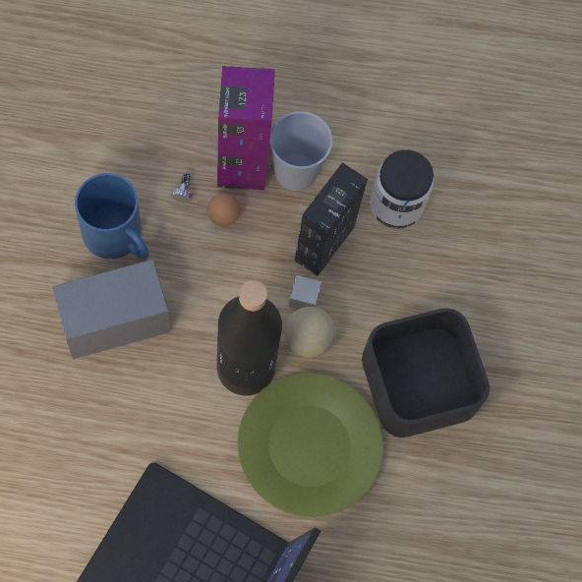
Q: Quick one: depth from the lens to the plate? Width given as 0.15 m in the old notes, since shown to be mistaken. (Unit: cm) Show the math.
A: Real span: about 18.3 cm
Edge pixels: (238, 445), (382, 445)
Apparent span = 382 - 238 = 144 px
Focal length: about 1350 px
Distance from the camera = focal length * real span / apparent span = 1350 * 18.3 / 144 = 171.6 cm
